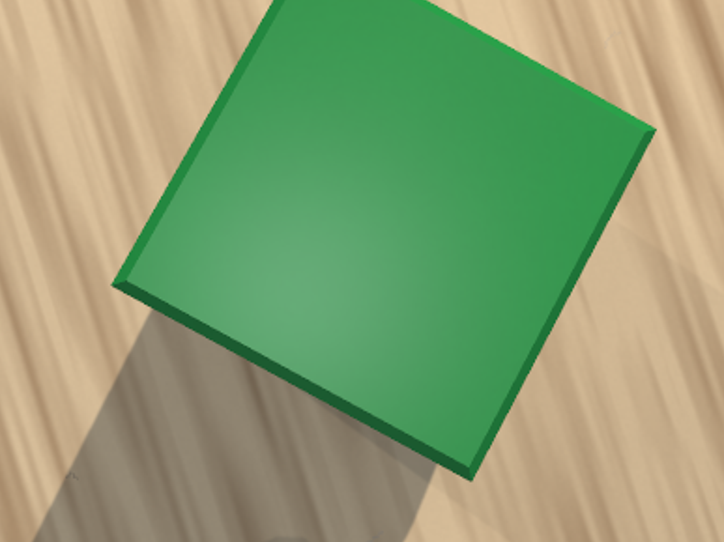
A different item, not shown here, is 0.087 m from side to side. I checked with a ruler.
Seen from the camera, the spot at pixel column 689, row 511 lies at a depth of 0.14 m.
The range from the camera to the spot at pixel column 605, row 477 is 0.14 m.
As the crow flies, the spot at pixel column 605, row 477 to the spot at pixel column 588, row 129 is 0.06 m.
